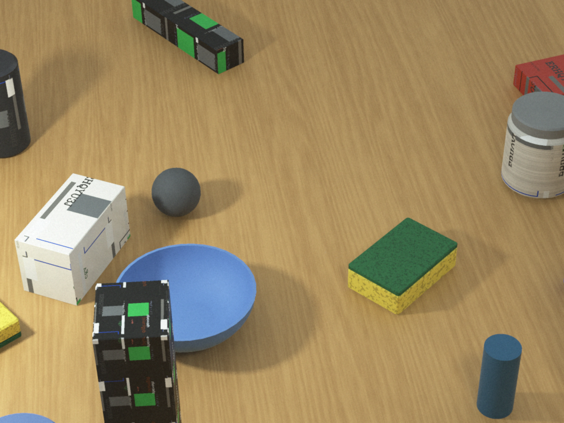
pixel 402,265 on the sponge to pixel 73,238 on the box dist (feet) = 1
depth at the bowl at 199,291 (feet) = 4
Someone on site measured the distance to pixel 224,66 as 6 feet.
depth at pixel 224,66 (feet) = 6
